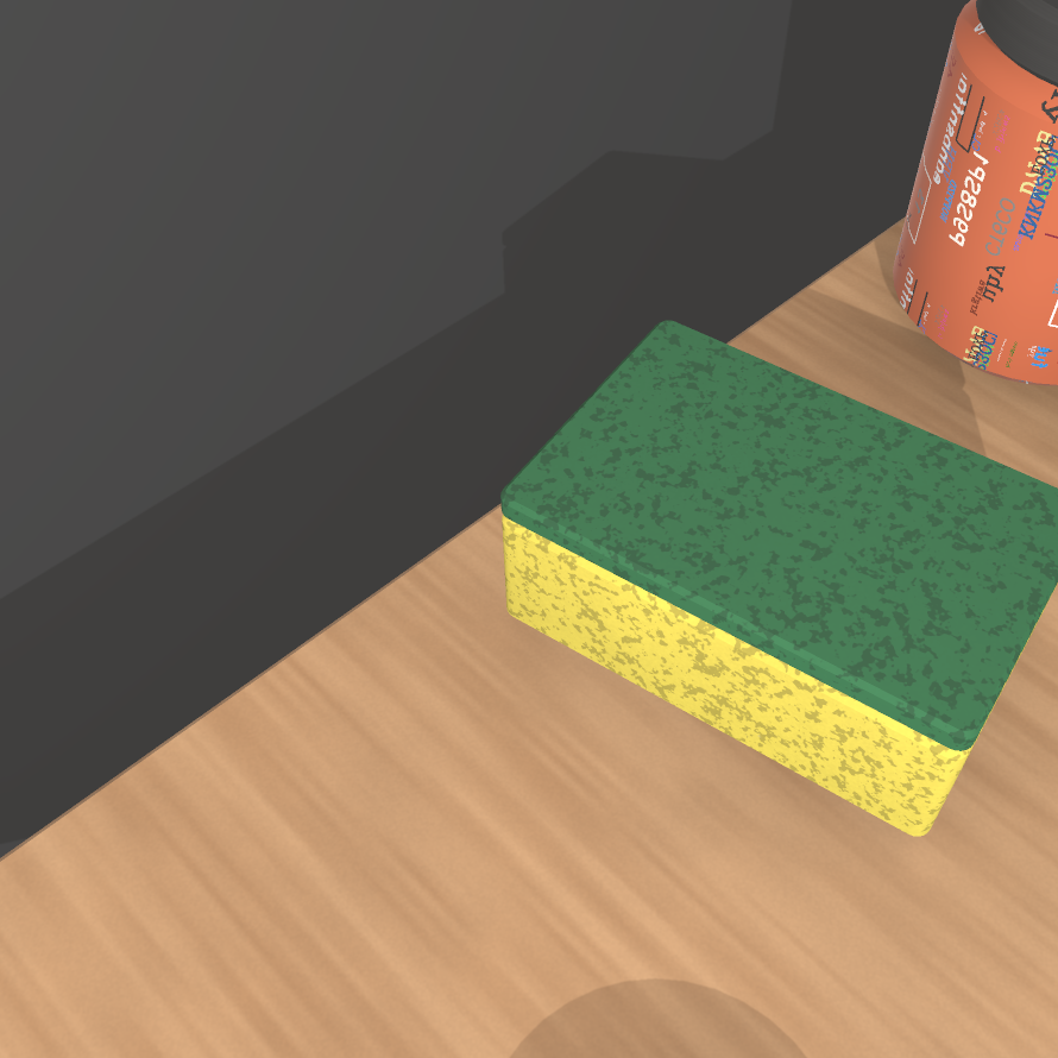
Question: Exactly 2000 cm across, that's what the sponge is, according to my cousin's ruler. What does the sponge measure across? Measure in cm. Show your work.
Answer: 2000 cm can't be right, so I'll go by the picture.
Distance ~ 23.7 cm
Endpoints: (552, 436), (1010, 674)
Size in pixels = sqrt((1010 - 552)**2 + (674 - 436)**2) = 516 px
Focal length ~ 1260 px
Physical size = distance * size in pixels / focal length = 23.7 * 516 / 1260 = 9.7 cm
